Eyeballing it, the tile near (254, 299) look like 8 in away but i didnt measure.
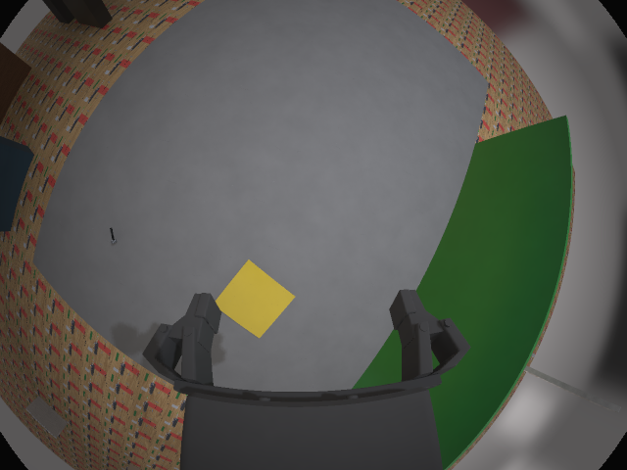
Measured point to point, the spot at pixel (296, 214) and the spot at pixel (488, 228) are 24 in apart.
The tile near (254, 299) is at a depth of 14 in.
